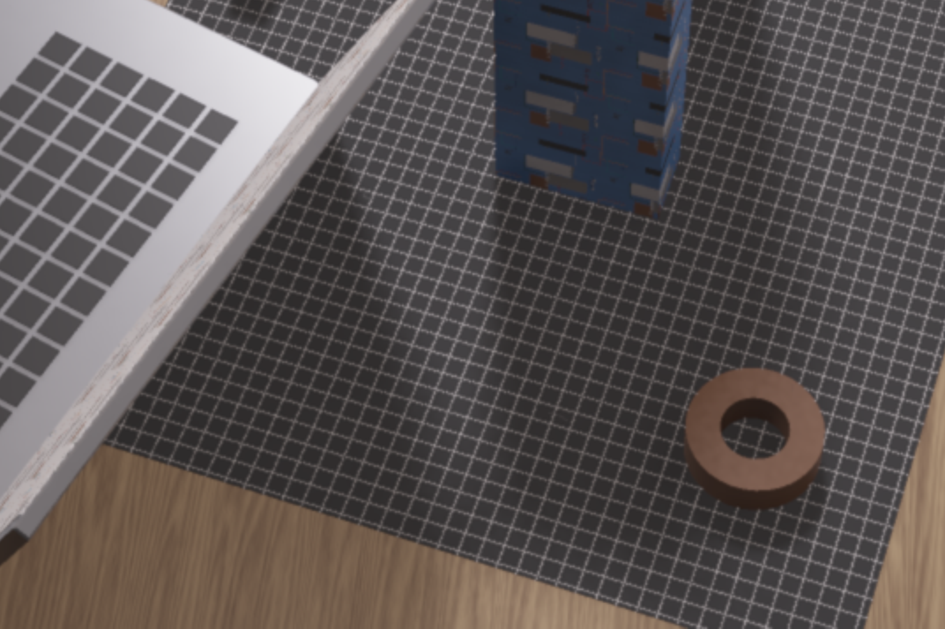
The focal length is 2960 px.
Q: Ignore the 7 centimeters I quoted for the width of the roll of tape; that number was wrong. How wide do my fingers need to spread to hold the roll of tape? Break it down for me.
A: Depth ~ 134.6 cm
Edge pixels: (684, 439), (824, 439)
Size in pixels = 824 - 684 = 140 px
True size = depth * size in pixels / focal length = 134.6 * 140 / 2960 = 6.4 cm
